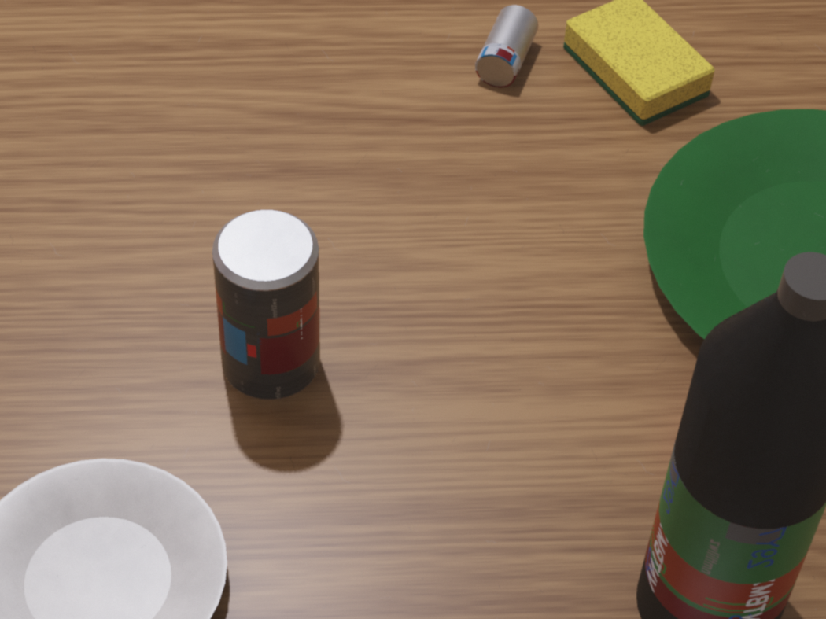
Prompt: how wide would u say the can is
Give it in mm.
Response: 64 millimeters, roughly.

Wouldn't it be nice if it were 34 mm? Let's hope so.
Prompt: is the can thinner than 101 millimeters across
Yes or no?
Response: yes

